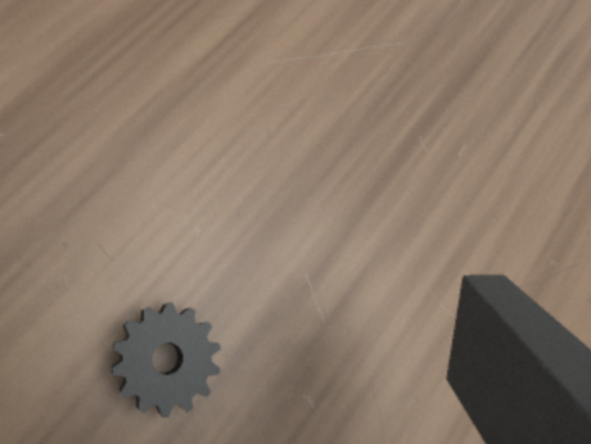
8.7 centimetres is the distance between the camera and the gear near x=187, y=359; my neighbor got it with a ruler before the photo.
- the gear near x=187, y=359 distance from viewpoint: 8.7 centimetres.
